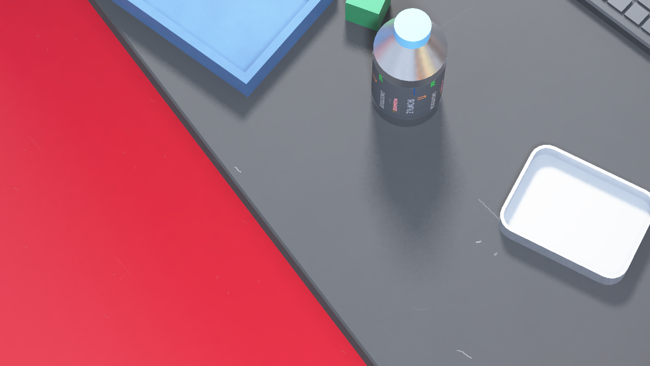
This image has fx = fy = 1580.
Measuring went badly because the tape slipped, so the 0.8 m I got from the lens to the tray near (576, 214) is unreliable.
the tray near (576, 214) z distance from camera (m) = 1.3
